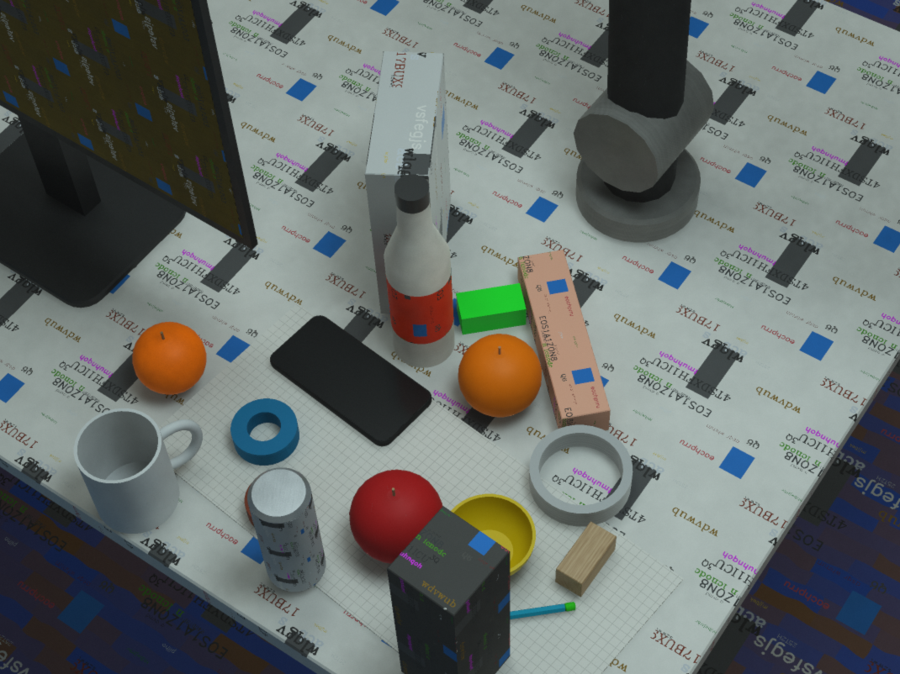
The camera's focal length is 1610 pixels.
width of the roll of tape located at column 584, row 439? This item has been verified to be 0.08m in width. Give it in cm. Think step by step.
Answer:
Physical size = 8.0 cm, as given
Answer: 8.0 cm
